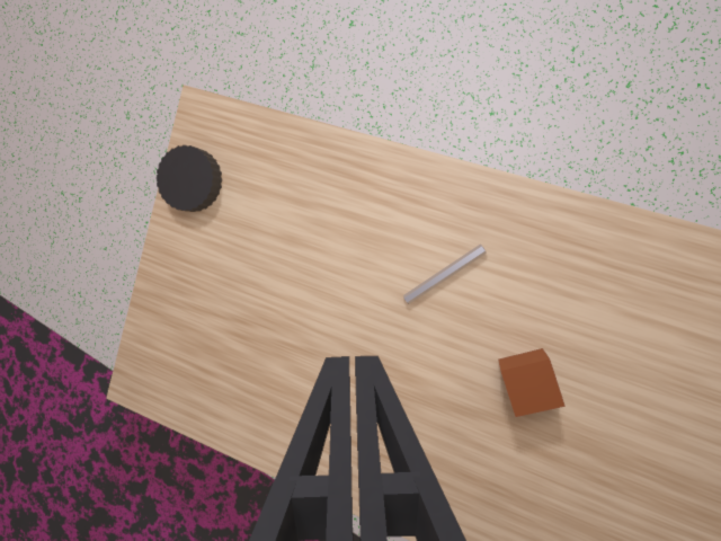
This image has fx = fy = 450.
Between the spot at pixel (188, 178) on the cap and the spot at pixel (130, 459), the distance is 1.31 m.
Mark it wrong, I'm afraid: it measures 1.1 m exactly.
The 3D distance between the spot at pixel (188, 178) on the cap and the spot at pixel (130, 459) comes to 1.1 m.
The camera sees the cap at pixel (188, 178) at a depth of 0.335 m.
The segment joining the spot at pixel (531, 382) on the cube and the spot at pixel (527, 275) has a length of 0.069 m.
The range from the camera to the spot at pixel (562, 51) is 0.281 m.
